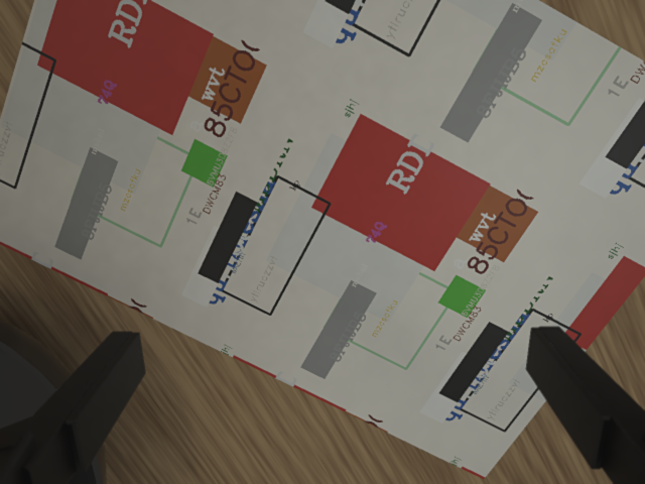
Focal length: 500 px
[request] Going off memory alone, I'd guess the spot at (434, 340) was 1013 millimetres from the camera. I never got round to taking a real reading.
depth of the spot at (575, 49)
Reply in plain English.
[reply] The camera is 206 millimetres from the spot at (575, 49).
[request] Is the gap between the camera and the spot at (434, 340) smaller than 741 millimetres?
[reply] yes
